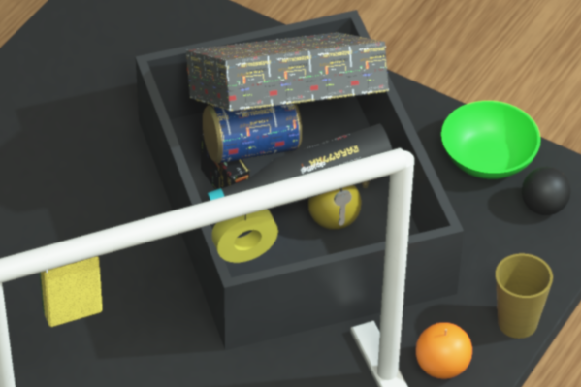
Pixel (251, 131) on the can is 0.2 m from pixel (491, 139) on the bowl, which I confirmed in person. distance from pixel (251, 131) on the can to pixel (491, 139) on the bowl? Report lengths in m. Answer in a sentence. The stated value is 0.2 m.
